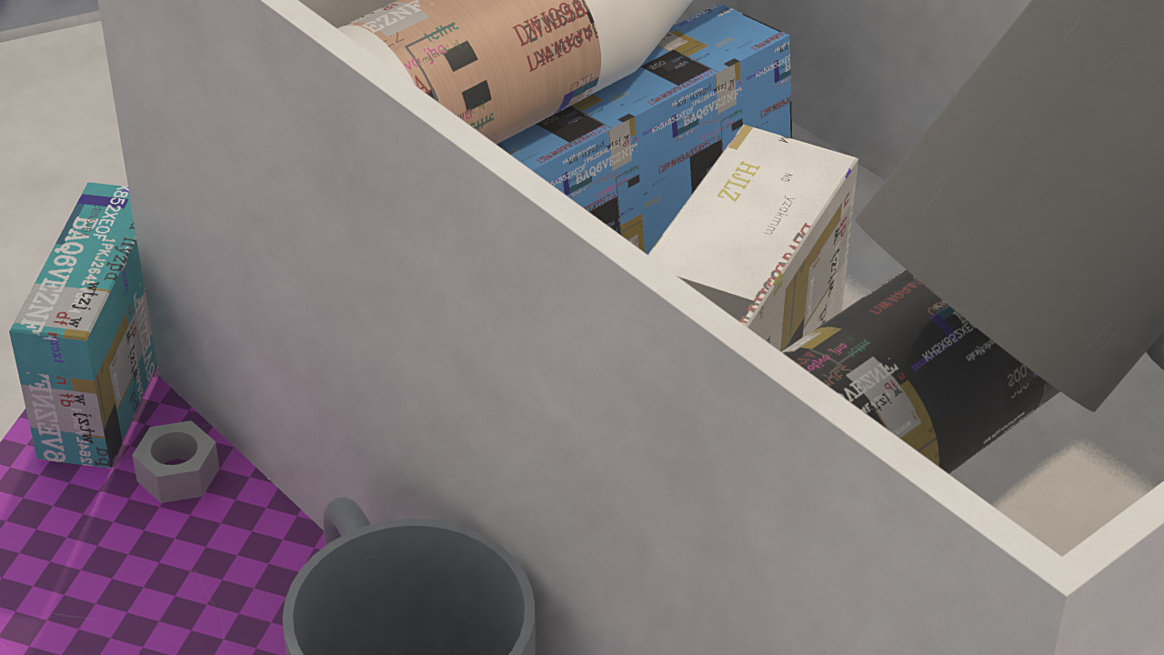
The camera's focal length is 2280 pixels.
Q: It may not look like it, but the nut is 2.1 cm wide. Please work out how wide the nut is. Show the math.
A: True span ≈ 2.1 cm (from the question)
There's nothing to calculate: the width is 2.1 cm.
